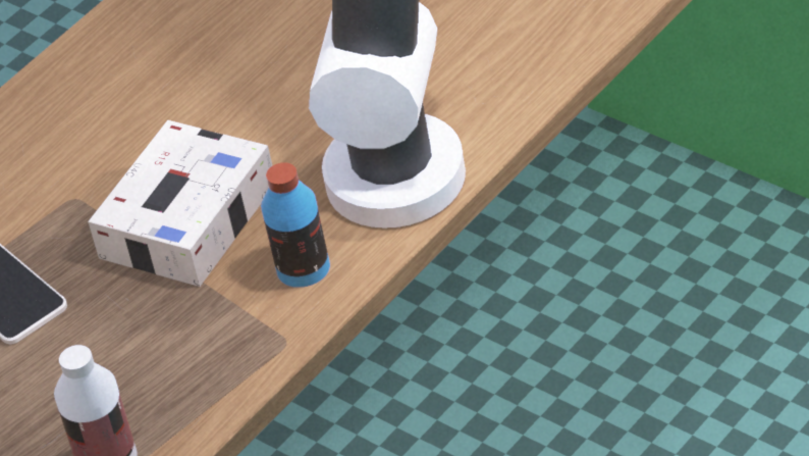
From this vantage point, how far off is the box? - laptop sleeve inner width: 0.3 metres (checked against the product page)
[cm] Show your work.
Actual span ≈ 13.3 cm
Opposite edges: (132, 165), (233, 239)
Span in the image = √((233 - 132)² + (239 - 165)²) = 125 px
Focal length ≈ 3100 px
Distance = focal length × actual span / span in the image = 3100 × 13.3 / 125 = 329.8 cm
